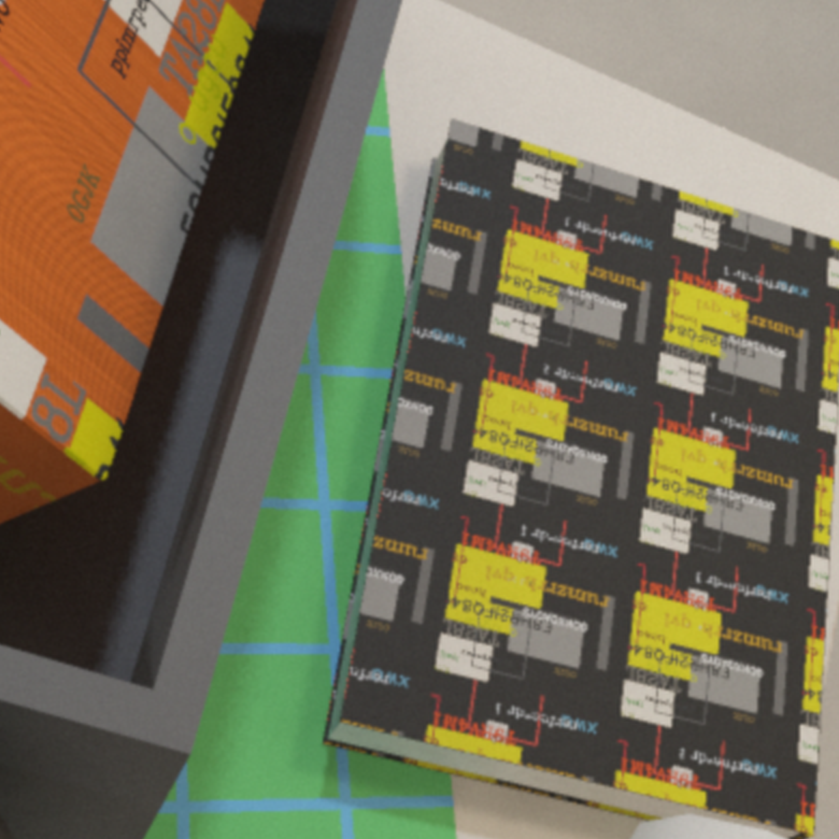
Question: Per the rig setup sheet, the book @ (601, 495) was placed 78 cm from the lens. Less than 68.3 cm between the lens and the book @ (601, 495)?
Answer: no

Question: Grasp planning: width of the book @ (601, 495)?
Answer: 22.7 cm

